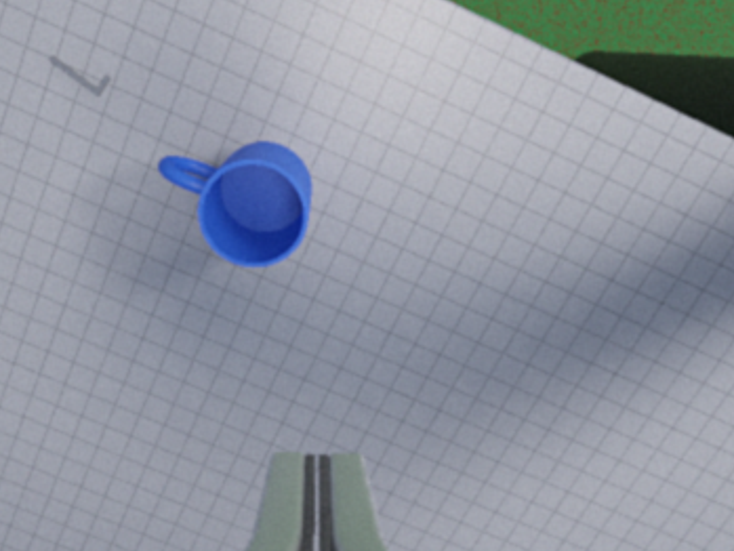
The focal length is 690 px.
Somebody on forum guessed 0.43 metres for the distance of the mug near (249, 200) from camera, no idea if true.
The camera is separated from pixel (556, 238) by 0.525 metres.
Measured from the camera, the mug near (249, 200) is 0.5 metres away.
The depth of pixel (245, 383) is 0.552 metres.
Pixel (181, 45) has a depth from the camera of 0.465 metres.
